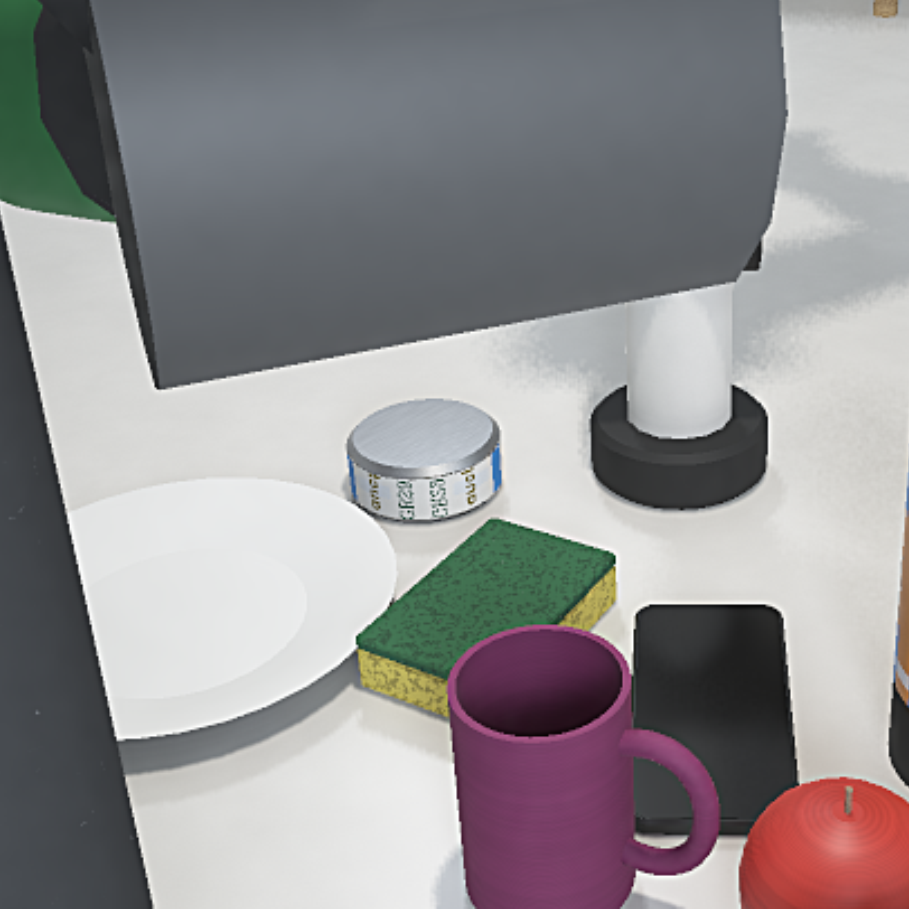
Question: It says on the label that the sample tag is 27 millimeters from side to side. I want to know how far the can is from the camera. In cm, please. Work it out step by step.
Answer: Actual span ≈ 8.0 cm
Opposite edges: (350, 466), (500, 455)
Span in the image = √((500 - 350)² + (466 - 455)²) = 150 px
Focal length ≈ 1500 px
Distance = focal length · actual span / span in the image = 1500 · 8.0 / 150 = 80.0 cm
